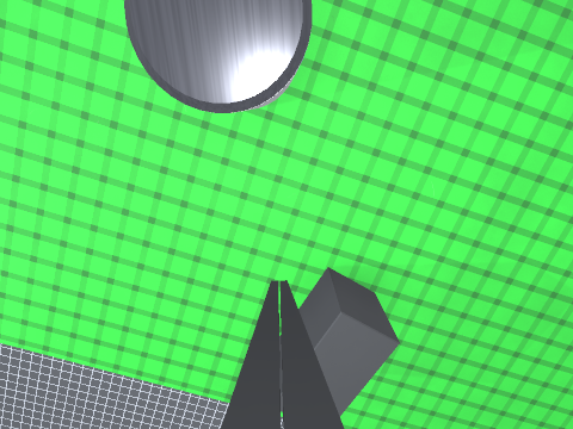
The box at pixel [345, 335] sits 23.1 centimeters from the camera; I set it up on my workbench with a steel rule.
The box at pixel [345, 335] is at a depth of 23.1 centimeters.
